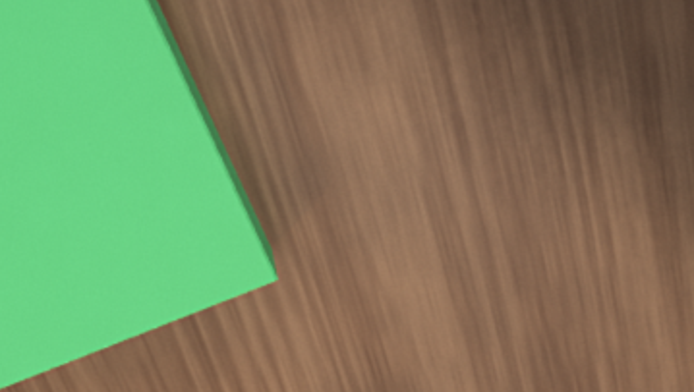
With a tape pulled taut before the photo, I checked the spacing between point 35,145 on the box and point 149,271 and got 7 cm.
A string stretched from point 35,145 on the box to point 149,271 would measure 7 cm.
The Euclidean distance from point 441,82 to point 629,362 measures 18 cm.
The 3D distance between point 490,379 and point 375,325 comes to 7 cm.
